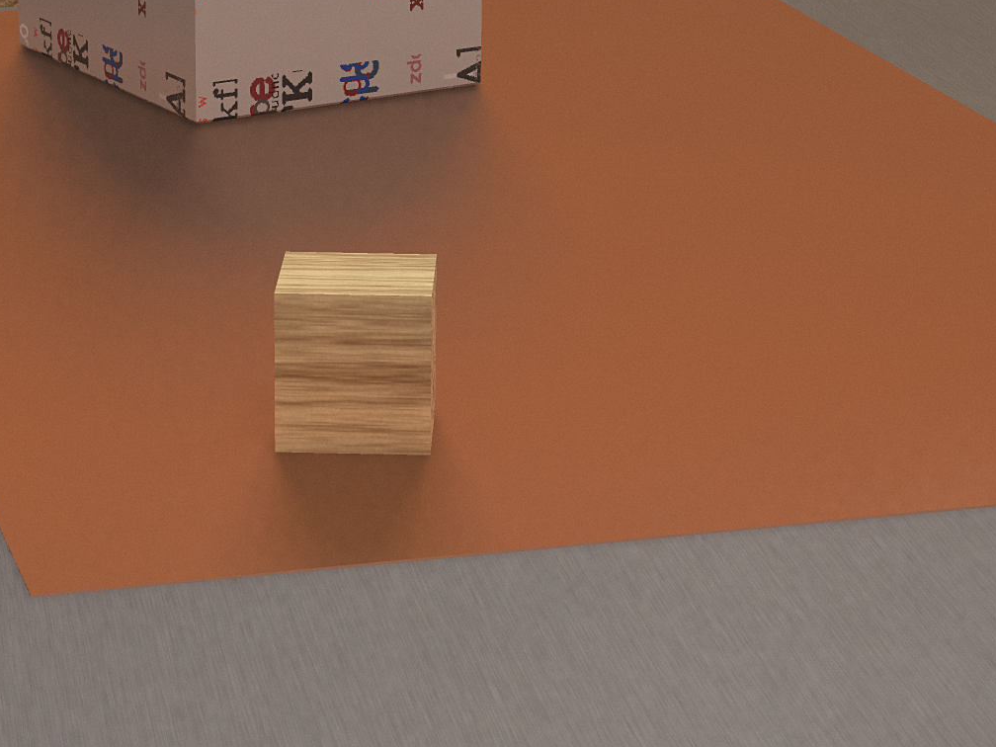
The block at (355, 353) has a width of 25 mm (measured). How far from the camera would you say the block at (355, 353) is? 544 mm.
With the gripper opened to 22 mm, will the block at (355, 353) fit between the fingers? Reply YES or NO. NO.
